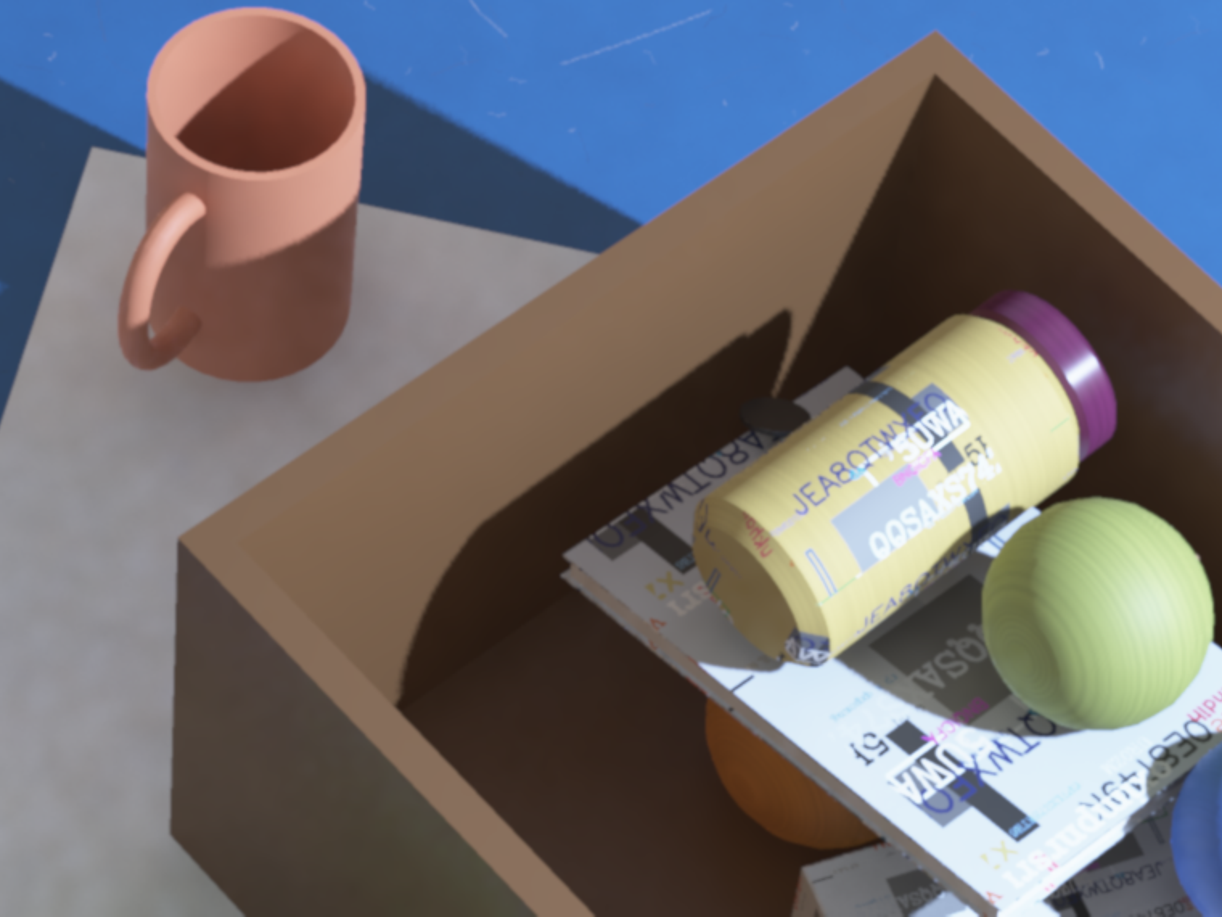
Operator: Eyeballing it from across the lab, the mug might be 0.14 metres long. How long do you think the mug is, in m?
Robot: 0.13
